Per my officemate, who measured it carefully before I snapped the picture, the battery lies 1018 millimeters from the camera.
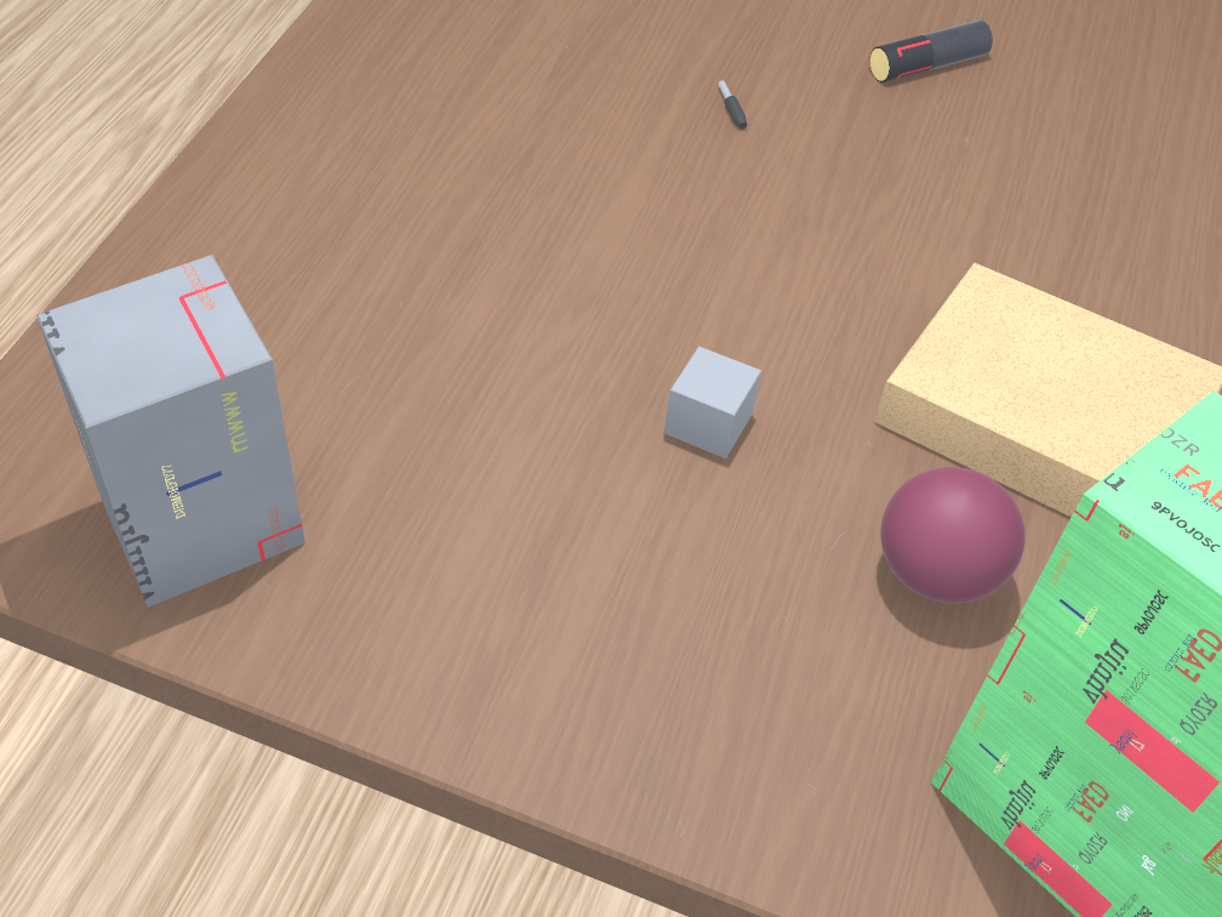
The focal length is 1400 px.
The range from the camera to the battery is 1018 millimeters.
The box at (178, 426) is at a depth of 665 millimeters.
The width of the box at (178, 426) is 94 millimeters.
